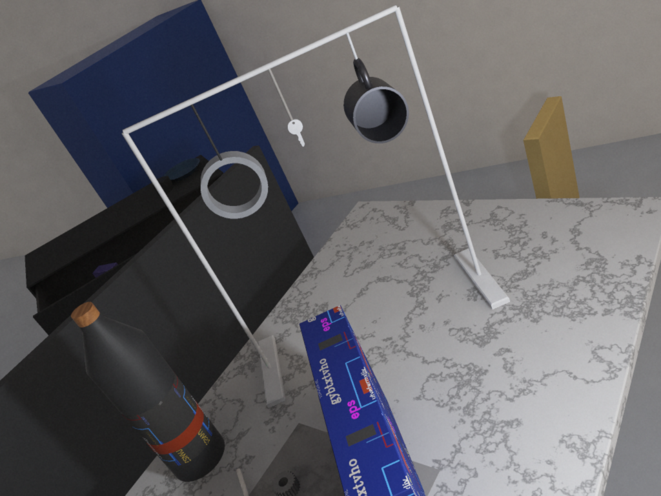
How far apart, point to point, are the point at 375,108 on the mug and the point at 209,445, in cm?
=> Around 54.8 cm.
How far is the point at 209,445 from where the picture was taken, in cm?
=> Around 87.1 cm.
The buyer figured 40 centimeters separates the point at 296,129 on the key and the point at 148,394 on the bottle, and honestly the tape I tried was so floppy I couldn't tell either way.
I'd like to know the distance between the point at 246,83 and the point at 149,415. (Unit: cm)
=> Around 253.4 cm.
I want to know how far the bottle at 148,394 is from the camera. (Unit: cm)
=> Around 78.7 cm.
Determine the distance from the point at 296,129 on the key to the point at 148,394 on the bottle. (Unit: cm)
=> Around 40.6 cm.
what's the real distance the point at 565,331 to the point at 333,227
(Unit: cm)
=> Around 230 cm.
